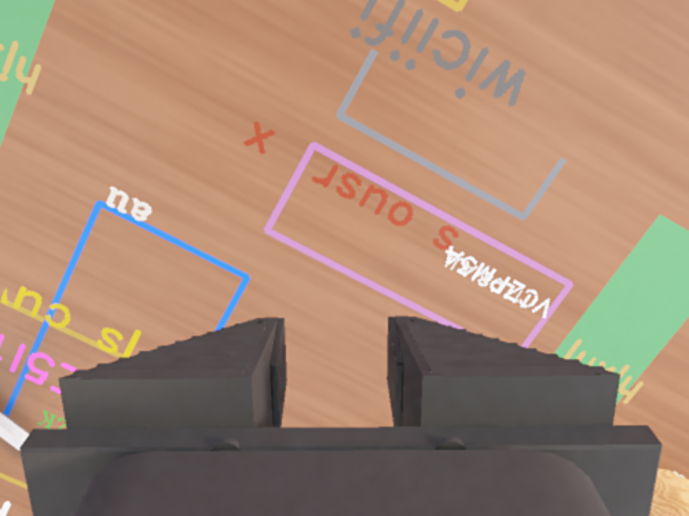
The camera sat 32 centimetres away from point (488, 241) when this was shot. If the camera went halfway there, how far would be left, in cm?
16 centimeters.
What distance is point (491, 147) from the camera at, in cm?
30.4 centimeters.
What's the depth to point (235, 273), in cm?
32.5 centimeters.
